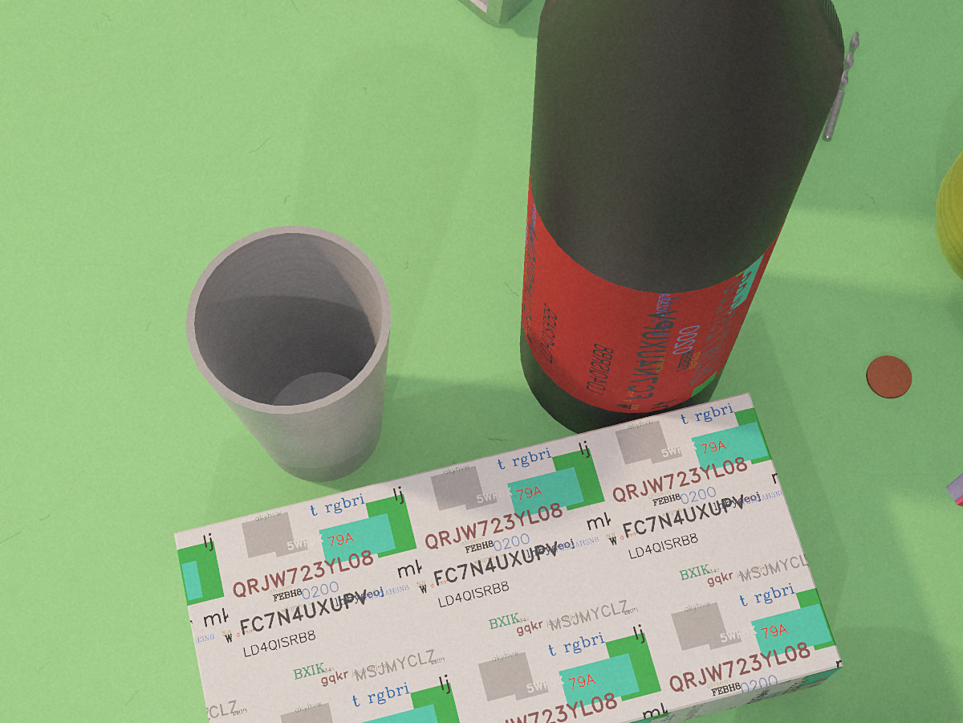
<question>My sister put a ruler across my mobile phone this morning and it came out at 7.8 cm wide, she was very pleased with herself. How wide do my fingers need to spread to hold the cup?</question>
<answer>7 cm.</answer>
